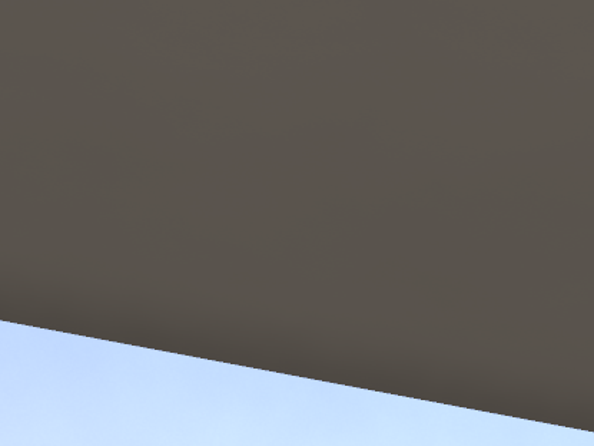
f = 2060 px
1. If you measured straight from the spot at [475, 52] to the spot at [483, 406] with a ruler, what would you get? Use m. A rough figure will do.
0.18 meters.
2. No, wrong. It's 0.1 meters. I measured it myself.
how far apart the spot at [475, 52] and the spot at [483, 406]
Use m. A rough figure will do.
0.1 meters.
